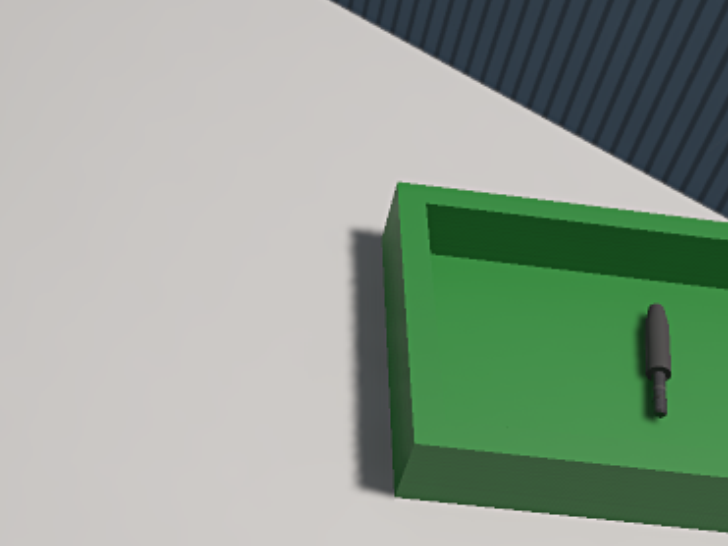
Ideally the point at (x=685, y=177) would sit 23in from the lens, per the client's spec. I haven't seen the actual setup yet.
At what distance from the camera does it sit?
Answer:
27in.
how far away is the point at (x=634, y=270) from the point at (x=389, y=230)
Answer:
3in.
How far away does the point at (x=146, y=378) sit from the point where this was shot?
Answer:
11in.
